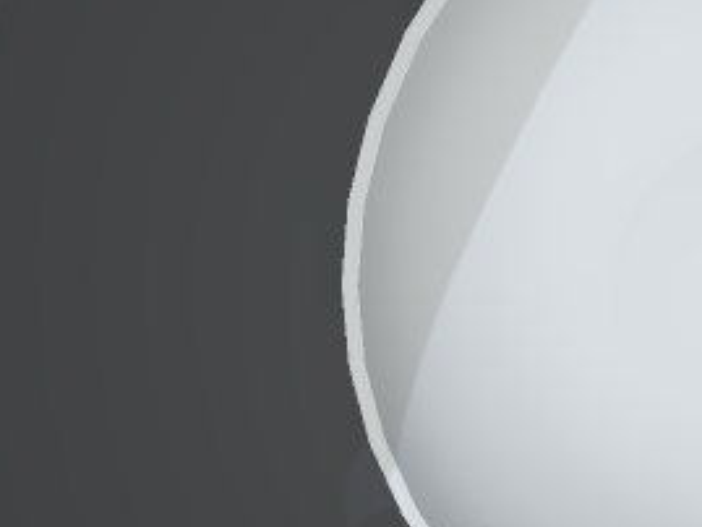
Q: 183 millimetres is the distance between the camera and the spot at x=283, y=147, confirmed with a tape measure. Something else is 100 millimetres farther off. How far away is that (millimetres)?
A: 283
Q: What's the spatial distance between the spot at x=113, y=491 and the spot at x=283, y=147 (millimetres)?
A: 104
